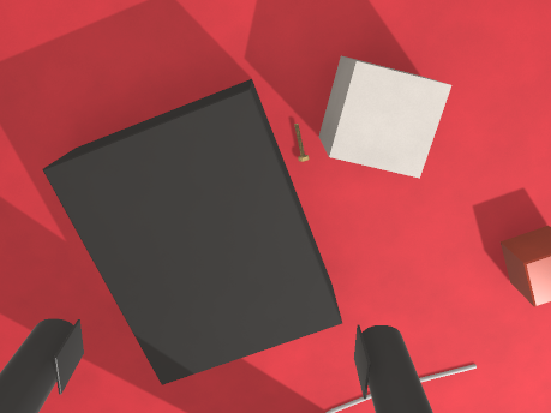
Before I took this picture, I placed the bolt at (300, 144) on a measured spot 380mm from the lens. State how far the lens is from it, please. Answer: 380mm, going by the figure you gave.
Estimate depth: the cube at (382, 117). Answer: 315mm from the camera.
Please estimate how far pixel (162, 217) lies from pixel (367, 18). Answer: Straight line: 207mm.
